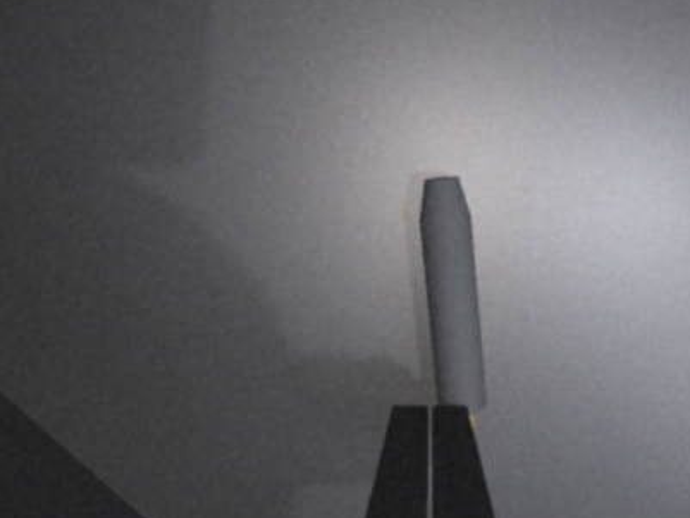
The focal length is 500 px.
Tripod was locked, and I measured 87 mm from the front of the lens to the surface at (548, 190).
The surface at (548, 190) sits 87 mm from the camera.
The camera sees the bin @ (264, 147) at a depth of 94 mm.
